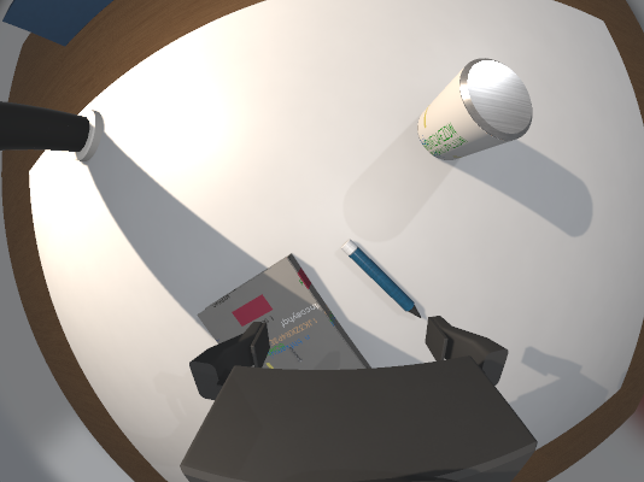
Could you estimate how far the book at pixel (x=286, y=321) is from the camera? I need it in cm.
28

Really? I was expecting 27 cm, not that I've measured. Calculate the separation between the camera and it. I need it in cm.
28

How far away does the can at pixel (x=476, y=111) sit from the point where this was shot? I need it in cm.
13

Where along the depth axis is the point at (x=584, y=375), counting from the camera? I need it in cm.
28

